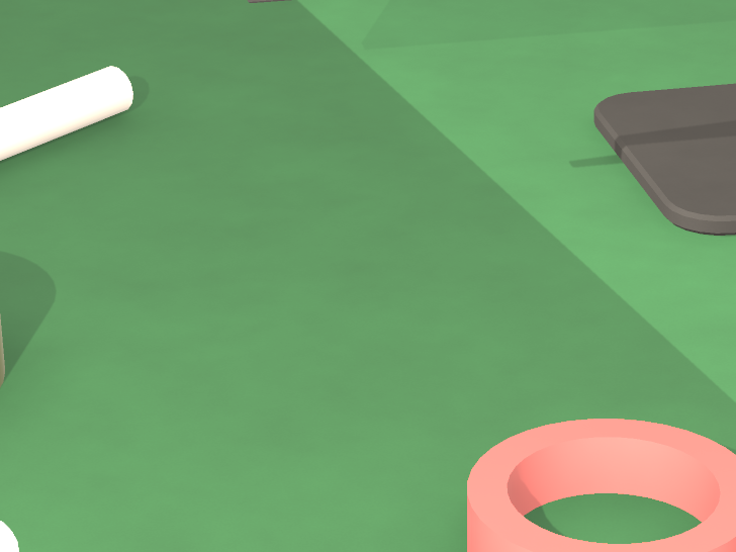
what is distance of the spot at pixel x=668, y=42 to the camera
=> 136.2 cm.
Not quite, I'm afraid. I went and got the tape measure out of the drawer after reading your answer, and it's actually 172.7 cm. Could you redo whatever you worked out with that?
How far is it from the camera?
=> 172.7 cm.
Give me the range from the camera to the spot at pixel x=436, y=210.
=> 146 cm.
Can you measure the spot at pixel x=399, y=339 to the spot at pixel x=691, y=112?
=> 35.5 cm.
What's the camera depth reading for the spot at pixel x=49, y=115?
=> 154.9 cm.
